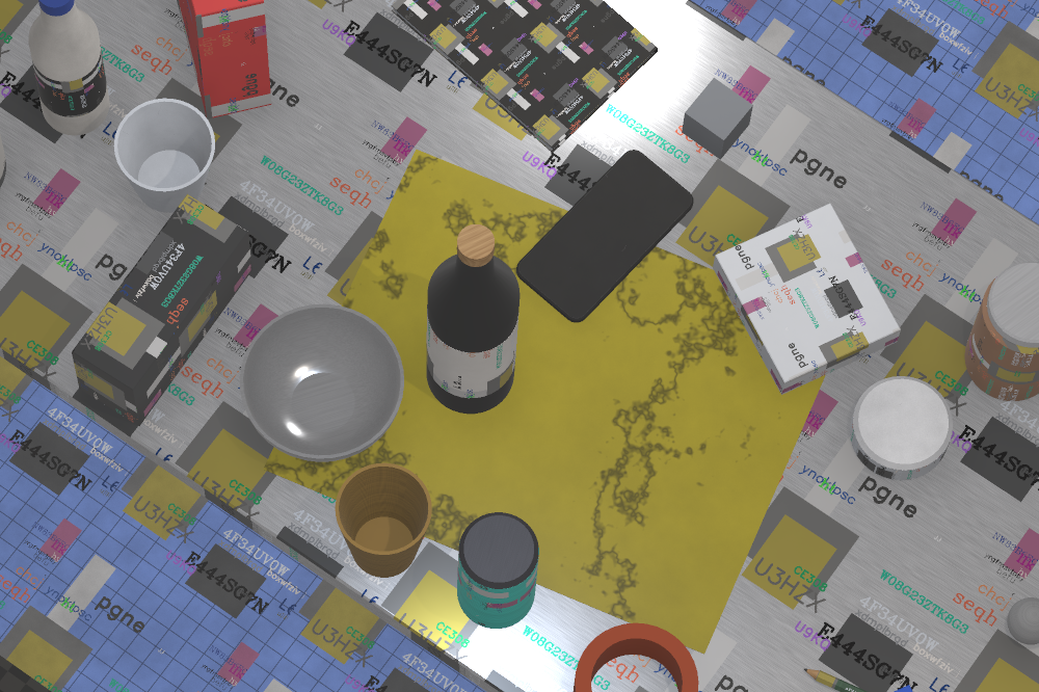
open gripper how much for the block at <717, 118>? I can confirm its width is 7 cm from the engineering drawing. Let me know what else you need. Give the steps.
Physical span: about 7.0 cm, as given
No estimate is needed, so the answer is 7.0 cm.
